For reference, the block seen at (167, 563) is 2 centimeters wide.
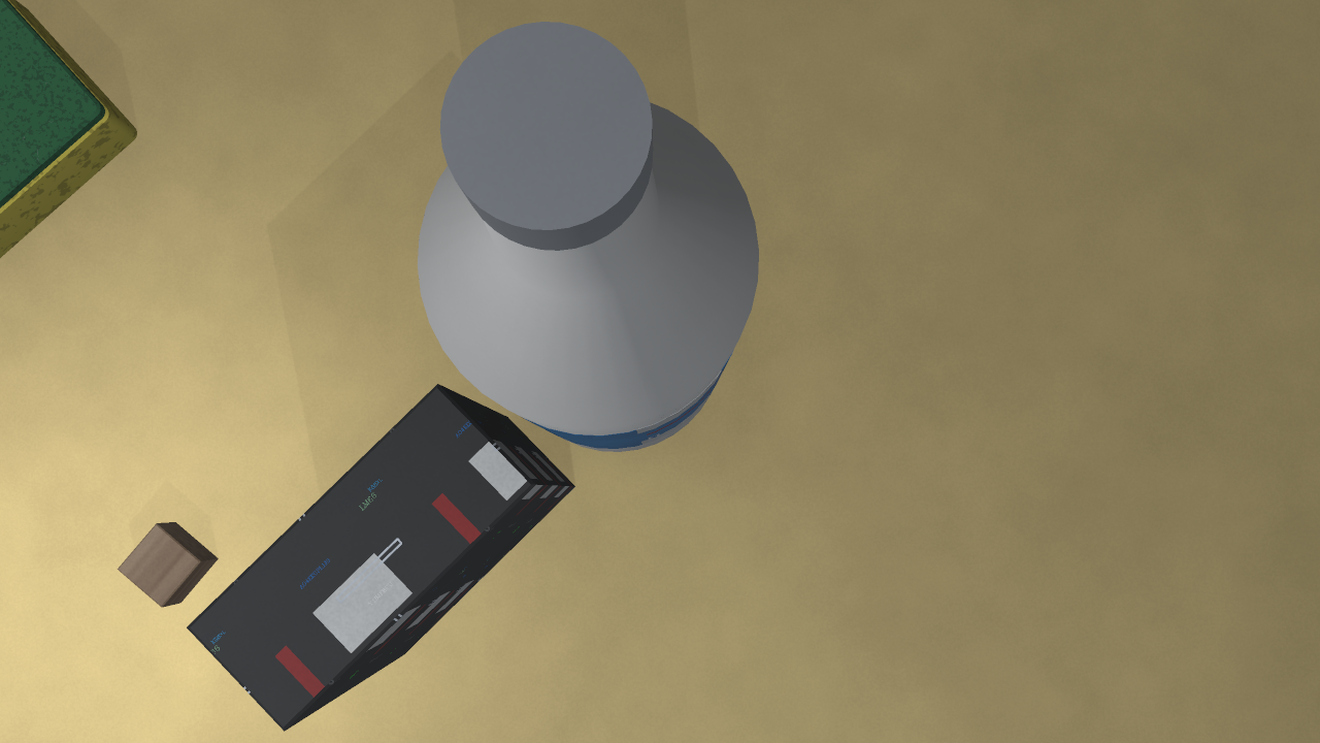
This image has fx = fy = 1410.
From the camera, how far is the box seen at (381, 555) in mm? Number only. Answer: 293
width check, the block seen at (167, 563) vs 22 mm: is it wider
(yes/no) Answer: no
